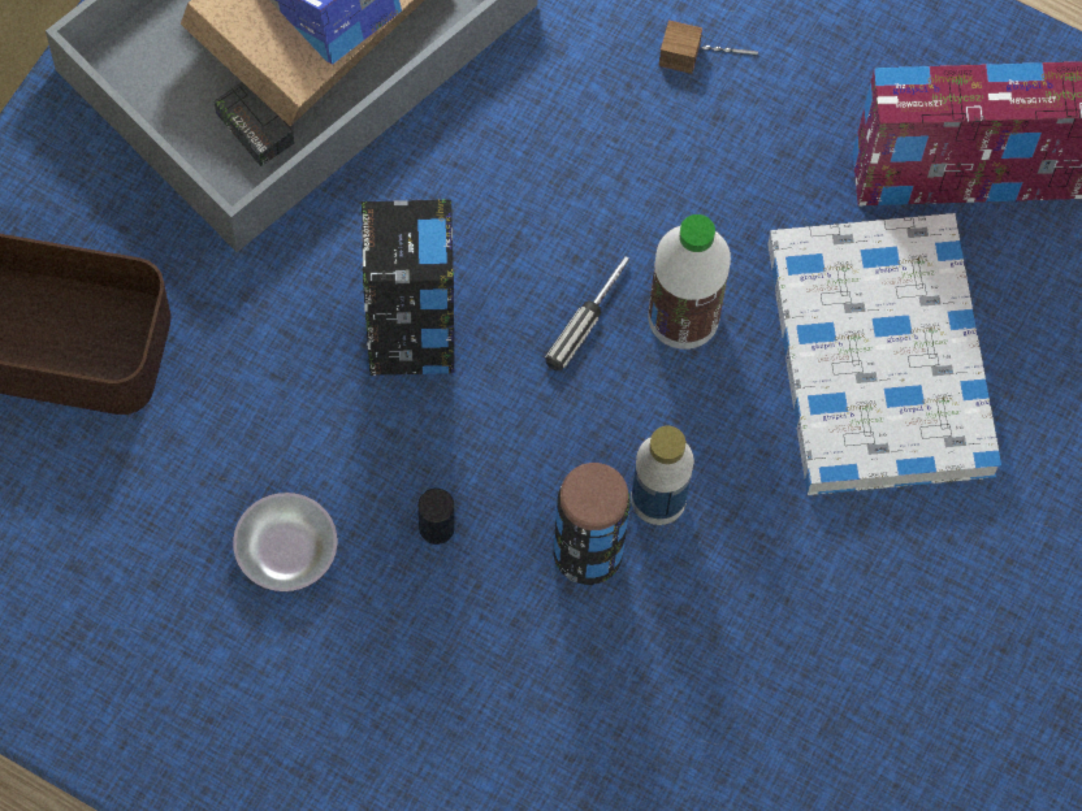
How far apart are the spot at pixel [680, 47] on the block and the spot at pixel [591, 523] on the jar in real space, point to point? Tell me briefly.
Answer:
~0.54m
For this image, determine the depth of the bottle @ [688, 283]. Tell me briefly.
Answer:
2.63m or so.
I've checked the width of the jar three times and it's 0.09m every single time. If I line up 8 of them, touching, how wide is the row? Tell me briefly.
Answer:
That comes to 0.72m.
